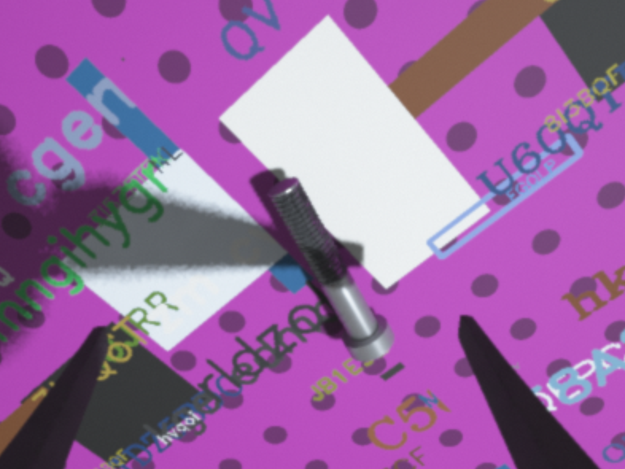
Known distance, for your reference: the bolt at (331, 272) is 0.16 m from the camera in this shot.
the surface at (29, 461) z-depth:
0.1 m
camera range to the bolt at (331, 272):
0.16 m
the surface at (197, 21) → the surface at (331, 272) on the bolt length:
0.07 m
